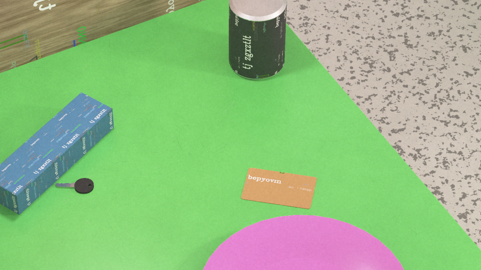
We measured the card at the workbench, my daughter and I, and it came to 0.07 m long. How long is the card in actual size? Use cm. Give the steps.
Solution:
Actual size = 7.0 cm (given)
No estimate is needed, so the answer is 7.0 cm.
